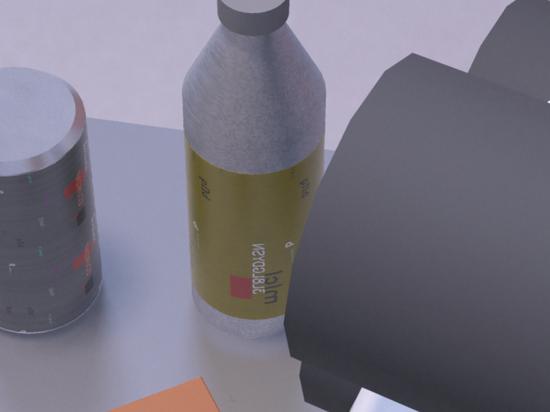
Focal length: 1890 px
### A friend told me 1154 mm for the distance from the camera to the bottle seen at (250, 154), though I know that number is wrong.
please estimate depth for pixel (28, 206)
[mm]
832

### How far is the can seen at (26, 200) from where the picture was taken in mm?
830

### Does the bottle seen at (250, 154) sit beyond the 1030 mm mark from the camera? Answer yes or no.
No

